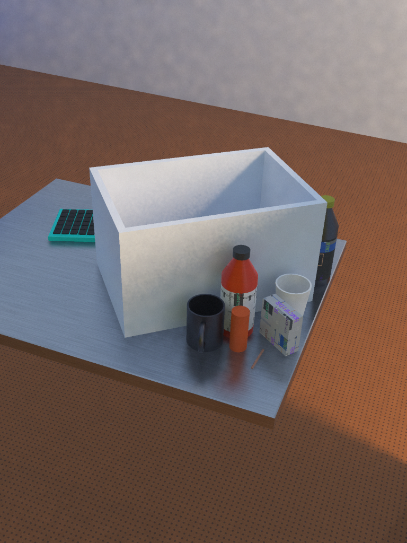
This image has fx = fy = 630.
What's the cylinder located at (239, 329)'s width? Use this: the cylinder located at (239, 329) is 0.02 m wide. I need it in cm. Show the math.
Real span = 2.0 cm (as stated)
Answer: 2.0 cm
